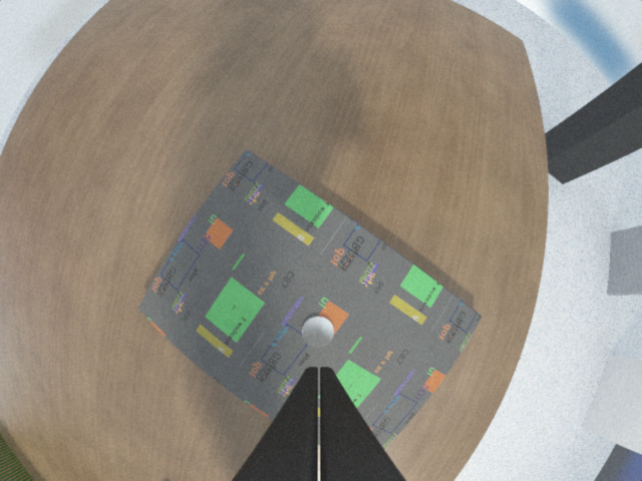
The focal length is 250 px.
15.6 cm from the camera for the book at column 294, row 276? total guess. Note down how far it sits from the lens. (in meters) about 0.153 metres
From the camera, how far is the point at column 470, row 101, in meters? about 0.192 metres
